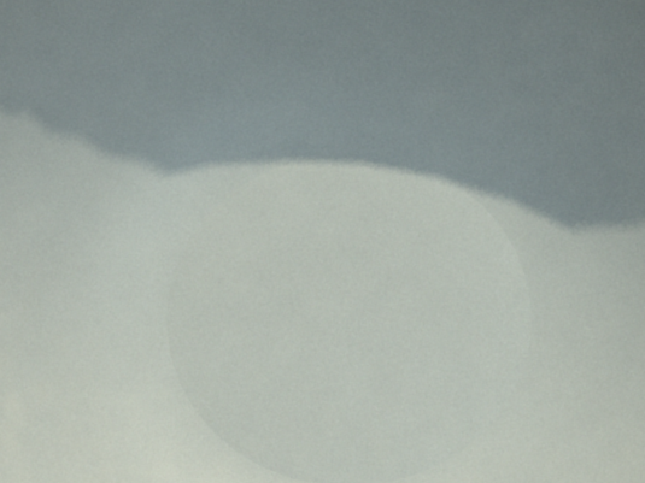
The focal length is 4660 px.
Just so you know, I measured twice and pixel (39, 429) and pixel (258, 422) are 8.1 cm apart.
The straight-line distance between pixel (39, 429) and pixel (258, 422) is 8.1 cm.
